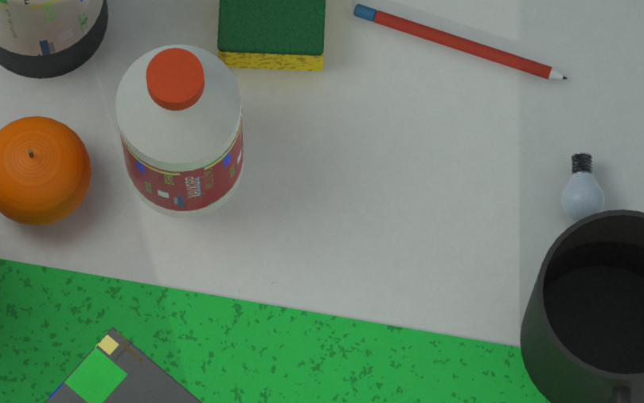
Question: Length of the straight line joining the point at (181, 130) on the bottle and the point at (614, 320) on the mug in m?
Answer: 0.28 metres

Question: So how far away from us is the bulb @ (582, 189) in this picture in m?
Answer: Looks like 1.53 metres.

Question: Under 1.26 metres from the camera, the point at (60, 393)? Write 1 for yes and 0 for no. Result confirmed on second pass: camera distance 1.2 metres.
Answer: 1

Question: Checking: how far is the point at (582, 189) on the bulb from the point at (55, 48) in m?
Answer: I get 0.28 metres.

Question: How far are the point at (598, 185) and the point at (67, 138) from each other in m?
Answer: 0.28 metres

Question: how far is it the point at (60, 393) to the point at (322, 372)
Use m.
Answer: I get 0.24 metres.

